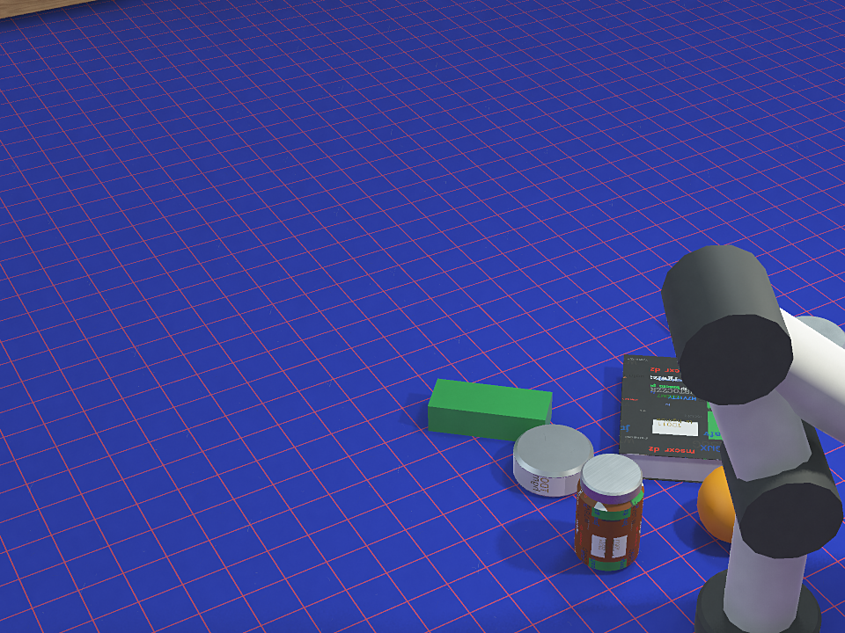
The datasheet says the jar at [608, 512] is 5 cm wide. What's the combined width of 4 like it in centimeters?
20 cm

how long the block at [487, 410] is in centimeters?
~11 cm

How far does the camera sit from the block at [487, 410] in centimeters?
~120 cm

